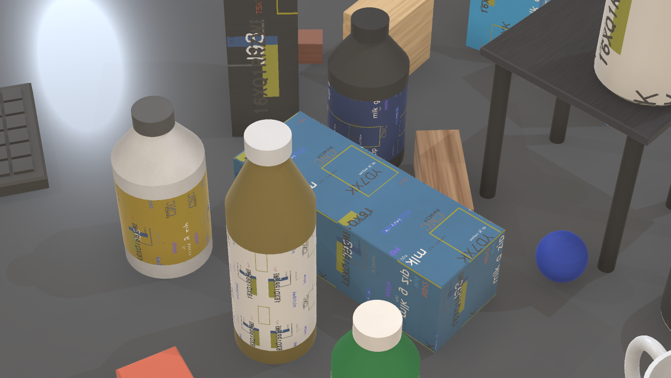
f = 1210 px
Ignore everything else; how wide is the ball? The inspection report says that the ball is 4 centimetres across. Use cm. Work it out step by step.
True span = 4.0 cm (given)
There's nothing to calculate: the width is 4.0 cm.
